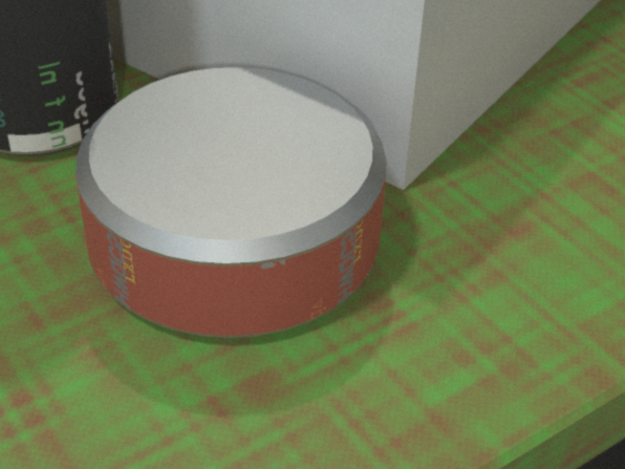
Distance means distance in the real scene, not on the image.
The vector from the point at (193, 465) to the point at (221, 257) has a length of 2 inches.
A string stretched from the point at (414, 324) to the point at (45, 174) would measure 5 inches.
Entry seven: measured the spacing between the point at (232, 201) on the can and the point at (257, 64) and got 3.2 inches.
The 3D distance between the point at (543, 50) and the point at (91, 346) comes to 8 inches.
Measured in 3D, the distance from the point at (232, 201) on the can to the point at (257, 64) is 3.2 inches.
